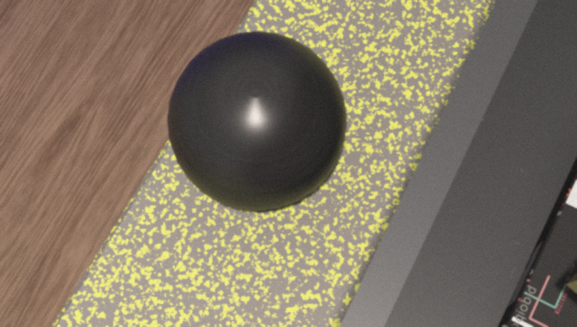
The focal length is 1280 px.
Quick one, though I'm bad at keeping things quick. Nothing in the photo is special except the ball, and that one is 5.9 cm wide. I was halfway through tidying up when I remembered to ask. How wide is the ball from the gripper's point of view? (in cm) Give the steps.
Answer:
Actual size = 5.9 cm, as given
There's nothing to calculate: the width is 5.9 cm.
